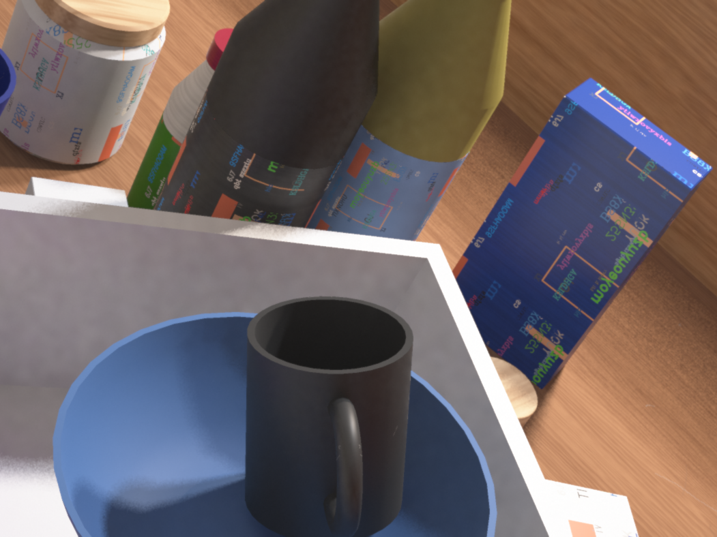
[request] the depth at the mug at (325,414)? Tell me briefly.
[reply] Approximately 22.2 inches.
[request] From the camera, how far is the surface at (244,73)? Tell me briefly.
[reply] Close to 26.4 inches.
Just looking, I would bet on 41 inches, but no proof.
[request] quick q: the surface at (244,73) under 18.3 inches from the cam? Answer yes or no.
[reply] no
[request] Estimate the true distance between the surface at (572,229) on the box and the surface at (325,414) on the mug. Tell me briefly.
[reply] Looks like 12.6 inches.
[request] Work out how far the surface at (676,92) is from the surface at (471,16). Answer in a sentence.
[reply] It comes to 14.7 inches.
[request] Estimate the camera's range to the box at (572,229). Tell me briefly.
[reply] Approximately 33.2 inches.
